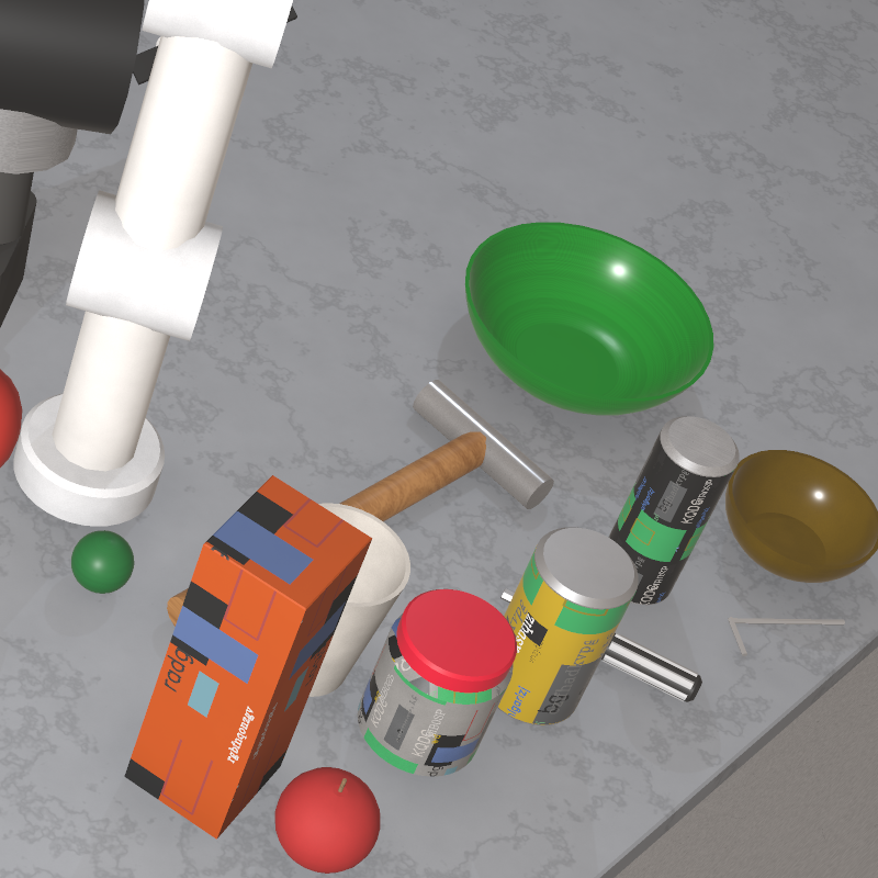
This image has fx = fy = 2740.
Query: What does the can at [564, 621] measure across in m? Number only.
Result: 0.06
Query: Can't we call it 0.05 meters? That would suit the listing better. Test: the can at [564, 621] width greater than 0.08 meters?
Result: no
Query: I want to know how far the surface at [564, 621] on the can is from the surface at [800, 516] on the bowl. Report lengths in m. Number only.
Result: 0.33
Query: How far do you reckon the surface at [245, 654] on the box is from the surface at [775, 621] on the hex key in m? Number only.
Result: 0.49
